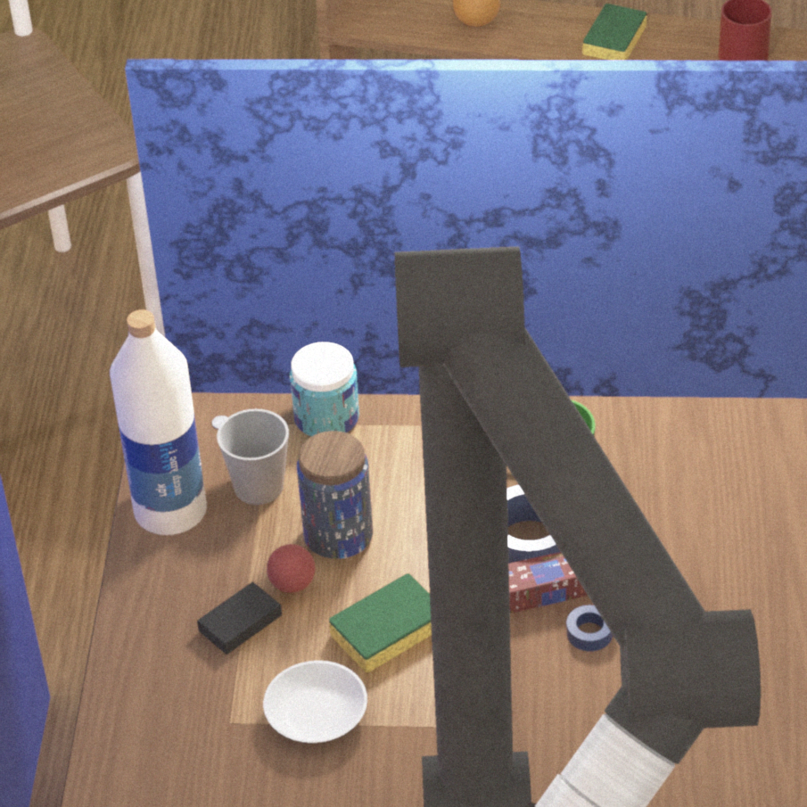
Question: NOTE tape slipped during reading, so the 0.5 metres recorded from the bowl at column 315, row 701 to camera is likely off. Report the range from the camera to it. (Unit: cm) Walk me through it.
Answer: Real span ≈ 11.4 cm
Edges: (264, 701), (366, 701)
Apparent span = 366 - 264 = 102 px
Focal length ≈ 2470 px
Depth = focal length * real span / apparent span = 2470 * 11.4 / 102 = 276.1 cm
